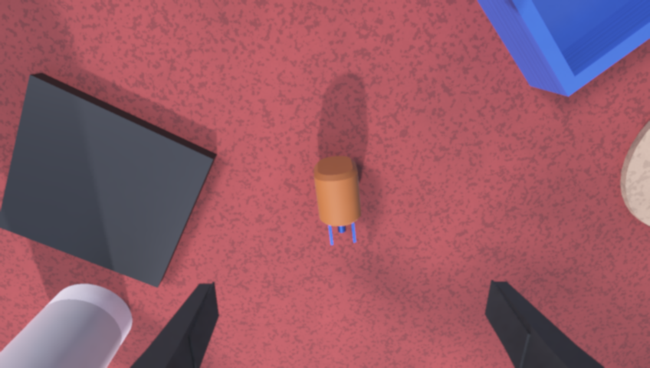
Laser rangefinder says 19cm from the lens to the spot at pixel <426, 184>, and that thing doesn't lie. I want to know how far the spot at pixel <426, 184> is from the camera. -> 19cm
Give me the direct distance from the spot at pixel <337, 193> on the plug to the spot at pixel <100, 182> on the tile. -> ~11cm
